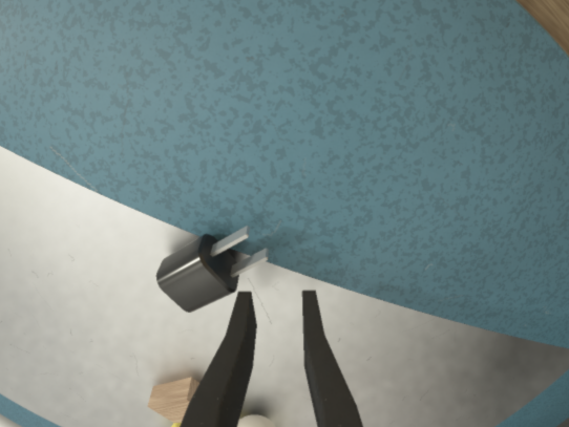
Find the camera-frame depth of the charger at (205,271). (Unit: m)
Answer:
0.122 meters.
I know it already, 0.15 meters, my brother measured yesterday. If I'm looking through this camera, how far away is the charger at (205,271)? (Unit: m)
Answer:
0.15 meters.
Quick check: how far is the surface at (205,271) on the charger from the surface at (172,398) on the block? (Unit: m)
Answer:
0.157 meters.
